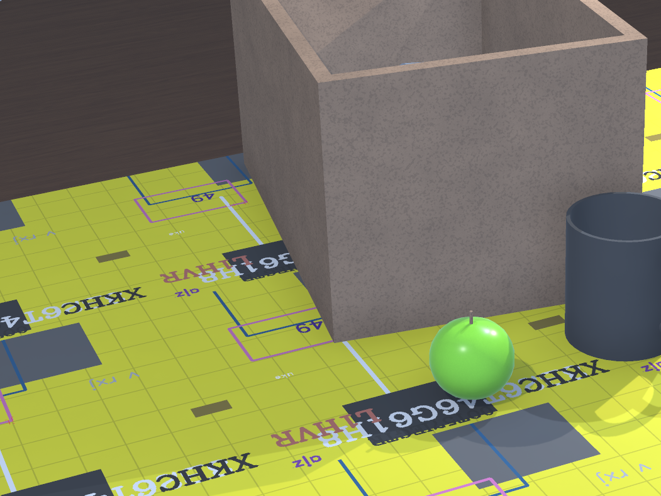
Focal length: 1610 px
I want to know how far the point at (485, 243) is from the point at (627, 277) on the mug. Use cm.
The distance is about 12.7 centimetres.
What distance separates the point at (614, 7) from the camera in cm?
About 425.1 centimetres.
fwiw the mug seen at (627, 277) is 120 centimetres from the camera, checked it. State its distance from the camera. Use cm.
Depth: 120 centimetres.
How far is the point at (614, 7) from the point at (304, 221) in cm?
It comes to 307.9 centimetres.
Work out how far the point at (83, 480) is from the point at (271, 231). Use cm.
40.2 centimetres
